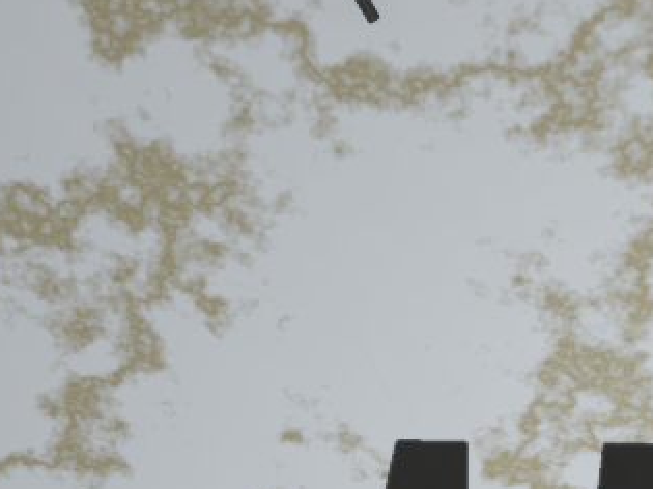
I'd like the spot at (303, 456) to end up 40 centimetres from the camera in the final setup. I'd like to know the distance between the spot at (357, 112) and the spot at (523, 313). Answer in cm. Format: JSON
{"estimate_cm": 10.4}
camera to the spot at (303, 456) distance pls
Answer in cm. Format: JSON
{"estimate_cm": 41.3}
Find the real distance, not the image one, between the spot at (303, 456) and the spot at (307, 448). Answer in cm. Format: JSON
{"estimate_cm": 0.5}
